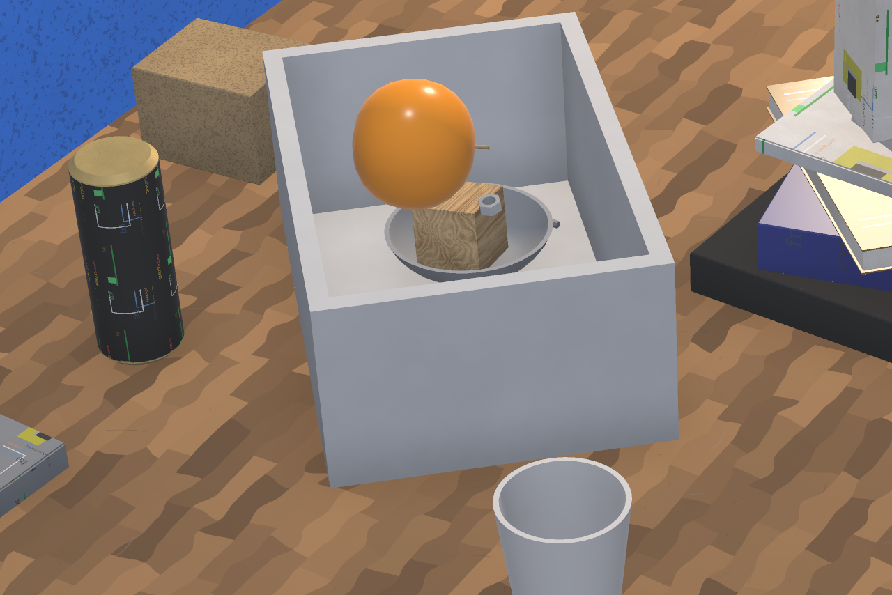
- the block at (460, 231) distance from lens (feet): 5.5
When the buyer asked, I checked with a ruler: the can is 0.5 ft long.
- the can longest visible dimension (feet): 0.5
